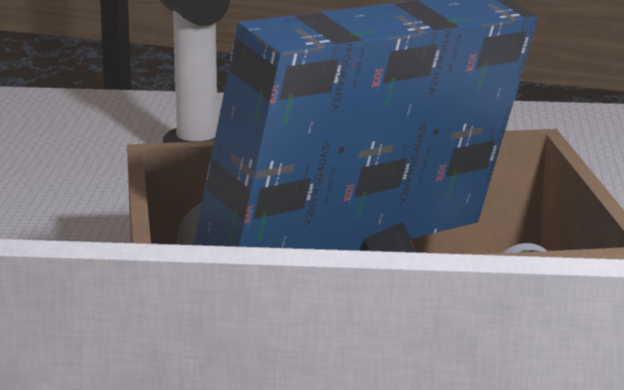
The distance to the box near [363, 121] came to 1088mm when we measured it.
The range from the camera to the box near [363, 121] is 1088mm.
